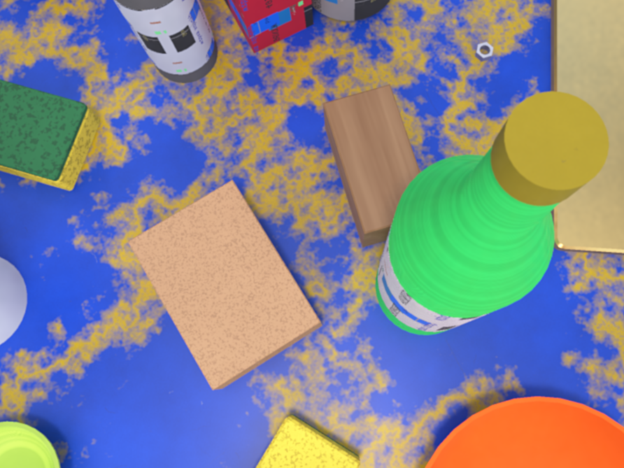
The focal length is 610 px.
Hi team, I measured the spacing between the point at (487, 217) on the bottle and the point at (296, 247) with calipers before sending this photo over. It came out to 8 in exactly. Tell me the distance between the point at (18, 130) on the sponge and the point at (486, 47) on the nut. 11 in.
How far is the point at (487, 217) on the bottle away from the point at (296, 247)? 8 in.
